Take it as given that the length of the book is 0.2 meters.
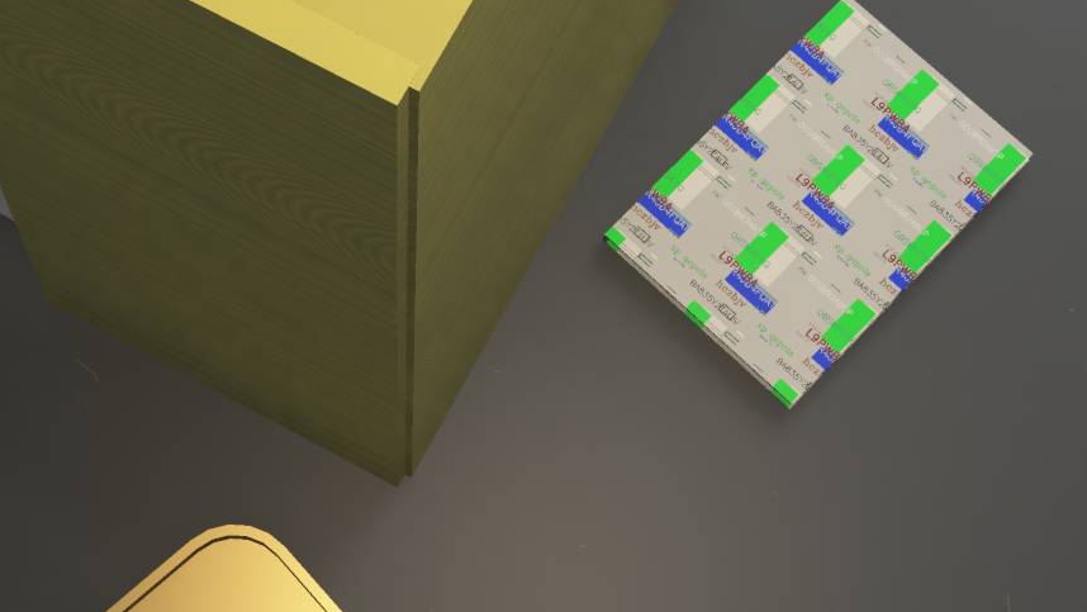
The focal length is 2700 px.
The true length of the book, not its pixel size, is 0.2 meters.
